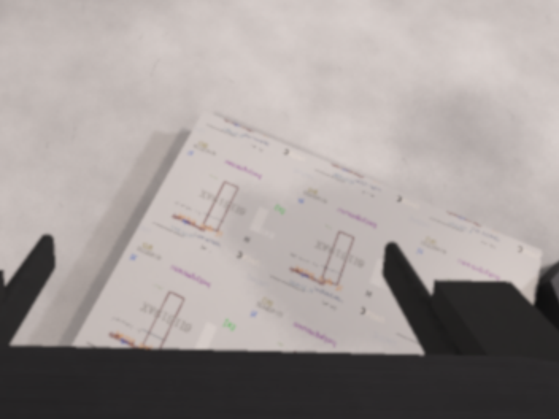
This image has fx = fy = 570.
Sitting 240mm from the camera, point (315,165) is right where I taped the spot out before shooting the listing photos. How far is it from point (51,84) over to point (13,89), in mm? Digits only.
17
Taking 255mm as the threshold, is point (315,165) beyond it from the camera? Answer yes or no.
no
